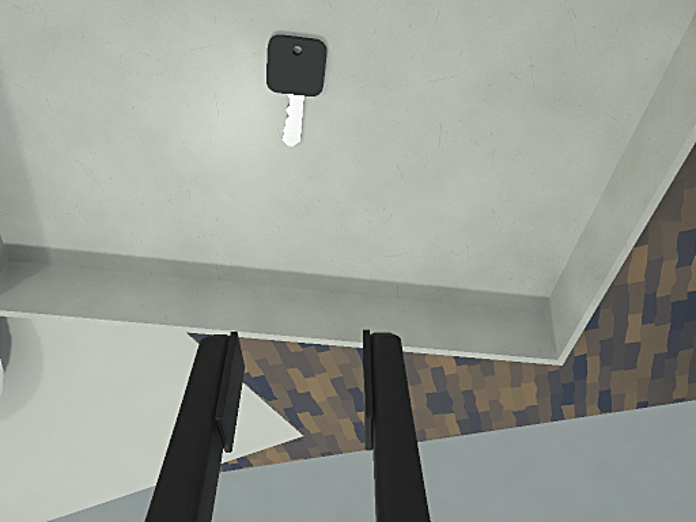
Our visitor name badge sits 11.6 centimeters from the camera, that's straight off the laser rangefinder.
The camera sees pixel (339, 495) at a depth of 237.5 centimeters.
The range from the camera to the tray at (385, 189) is 29.8 centimeters.
